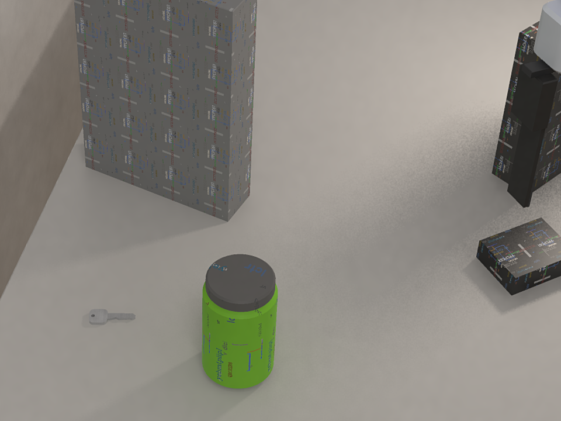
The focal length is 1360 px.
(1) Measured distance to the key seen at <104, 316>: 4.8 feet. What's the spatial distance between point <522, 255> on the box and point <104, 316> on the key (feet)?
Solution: I get 1.5 feet.
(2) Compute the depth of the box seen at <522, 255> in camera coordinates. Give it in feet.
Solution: The depth is 5 feet.
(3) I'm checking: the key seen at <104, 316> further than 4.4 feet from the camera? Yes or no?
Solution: yes
